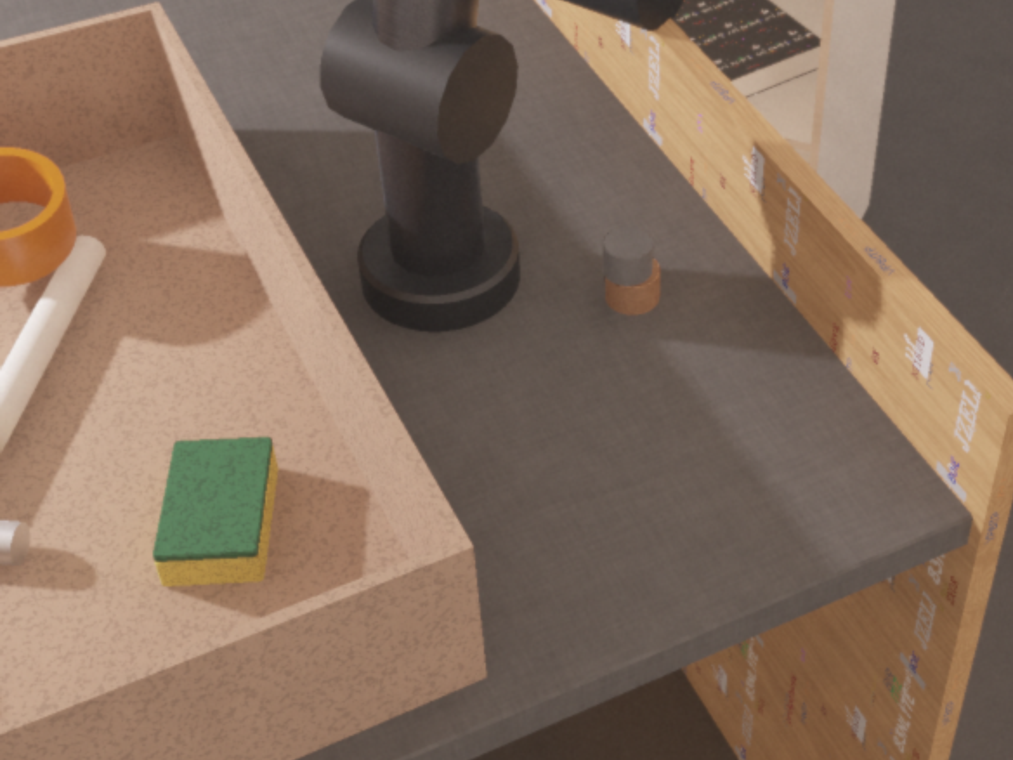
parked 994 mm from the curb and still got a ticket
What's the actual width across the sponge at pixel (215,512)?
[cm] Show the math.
Depth: about 99.9 cm
Endpoints: (162, 504), (270, 518)
Apparent span = sqrt((270 - 162)^2 + (518 - 504)^2) = 109 px
Focal length: about 1630 px
True span = depth * apparent span / focal length = 99.9 * 109 / 1630 = 6.7 cm
